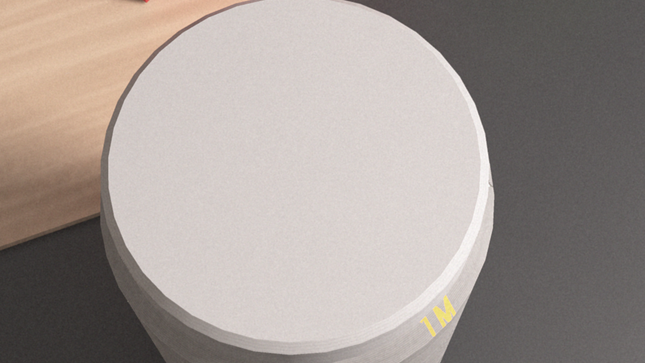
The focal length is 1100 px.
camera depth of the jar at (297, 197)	8.8 inches
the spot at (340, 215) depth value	8.8 inches
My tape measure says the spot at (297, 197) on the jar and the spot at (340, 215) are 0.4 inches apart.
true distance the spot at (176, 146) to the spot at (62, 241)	5.8 inches
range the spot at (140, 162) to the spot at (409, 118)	2.4 inches
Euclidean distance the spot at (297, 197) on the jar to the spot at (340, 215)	0.4 inches
